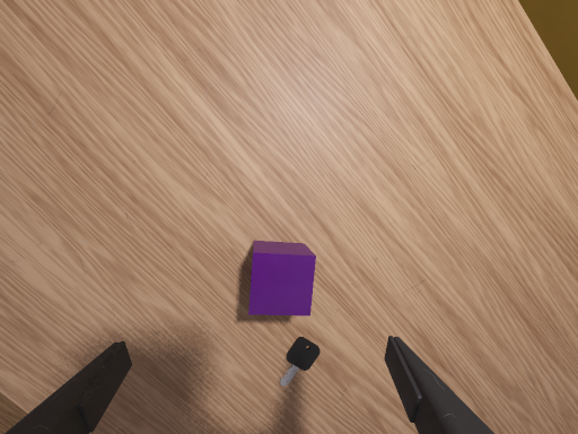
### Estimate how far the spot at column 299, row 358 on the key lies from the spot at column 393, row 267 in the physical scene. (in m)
approx 0.109 metres

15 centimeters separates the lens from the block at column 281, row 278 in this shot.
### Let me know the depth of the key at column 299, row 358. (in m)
0.193 metres from the camera.

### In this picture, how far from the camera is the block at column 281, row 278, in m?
No need to estimate: it's 0.15 metres.

